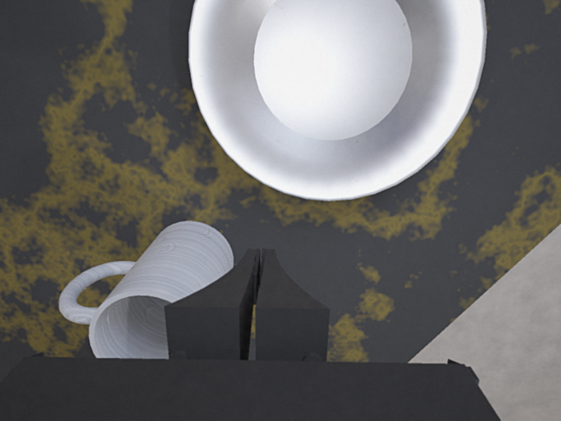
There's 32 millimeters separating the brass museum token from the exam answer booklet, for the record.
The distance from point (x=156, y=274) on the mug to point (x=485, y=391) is 1453 millimeters.
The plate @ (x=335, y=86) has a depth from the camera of 261 millimeters.
